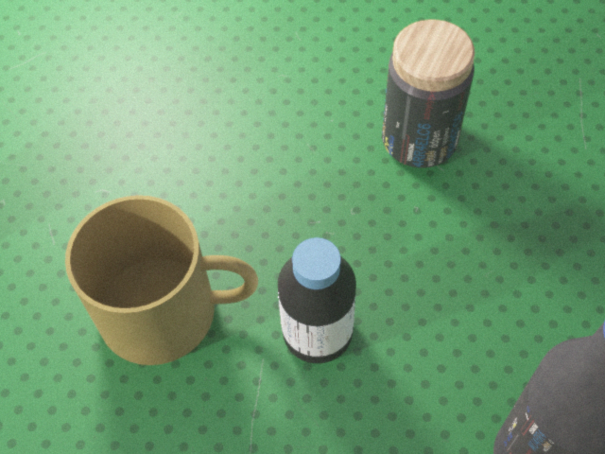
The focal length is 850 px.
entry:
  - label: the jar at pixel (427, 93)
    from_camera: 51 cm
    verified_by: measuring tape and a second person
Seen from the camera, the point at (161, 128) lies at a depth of 60.1 cm.
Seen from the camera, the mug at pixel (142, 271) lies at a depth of 54.1 cm.
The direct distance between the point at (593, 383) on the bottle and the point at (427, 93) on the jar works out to 22 cm.
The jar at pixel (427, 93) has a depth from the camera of 51 cm.
